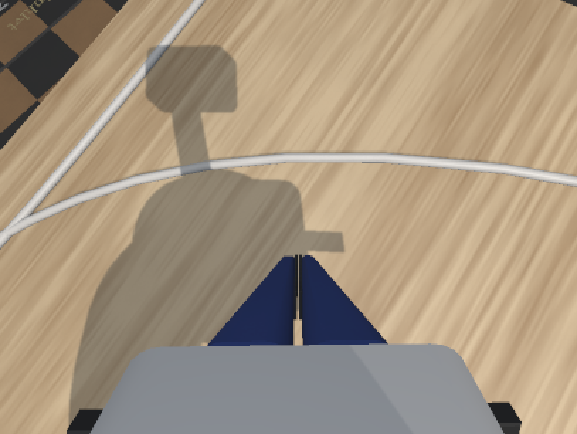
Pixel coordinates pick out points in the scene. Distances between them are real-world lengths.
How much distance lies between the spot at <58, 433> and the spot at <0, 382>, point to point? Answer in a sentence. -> That's roughly 4.3cm.
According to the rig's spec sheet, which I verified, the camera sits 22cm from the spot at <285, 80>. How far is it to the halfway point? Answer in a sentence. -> It works out to 11cm.
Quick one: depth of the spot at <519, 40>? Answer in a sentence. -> It's 20.1cm away.
